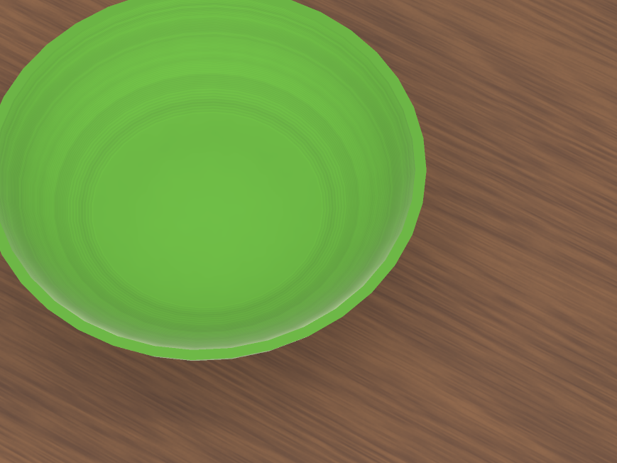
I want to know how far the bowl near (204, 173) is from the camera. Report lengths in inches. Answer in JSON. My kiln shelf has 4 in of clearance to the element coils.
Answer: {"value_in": 27}
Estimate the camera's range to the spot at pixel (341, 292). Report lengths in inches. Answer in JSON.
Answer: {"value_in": 26}
